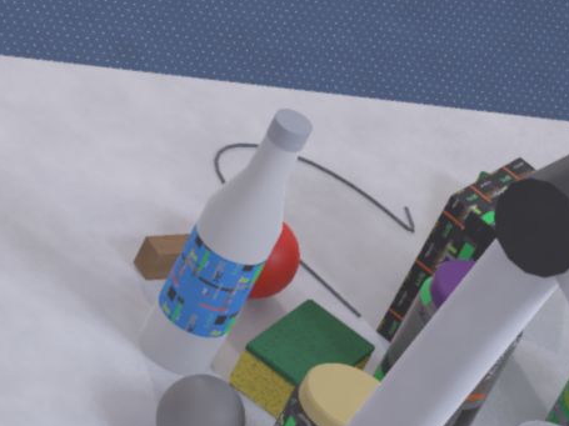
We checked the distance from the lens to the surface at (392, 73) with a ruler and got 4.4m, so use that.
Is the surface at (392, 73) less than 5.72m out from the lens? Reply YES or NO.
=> YES.
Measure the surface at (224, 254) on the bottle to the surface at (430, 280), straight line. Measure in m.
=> 0.12
